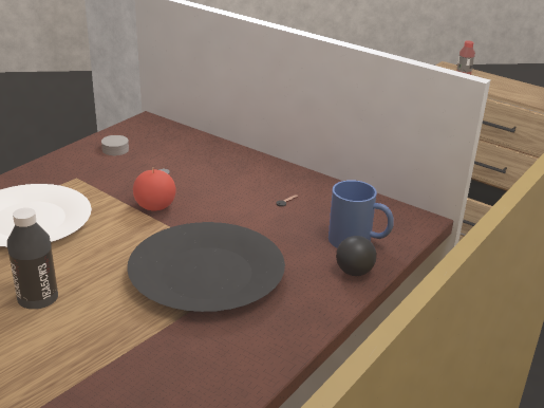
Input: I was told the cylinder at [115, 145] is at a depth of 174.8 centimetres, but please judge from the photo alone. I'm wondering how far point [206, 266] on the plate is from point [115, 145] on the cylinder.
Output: About 44.4 centimetres.
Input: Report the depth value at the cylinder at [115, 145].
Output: About 155.2 centimetres.
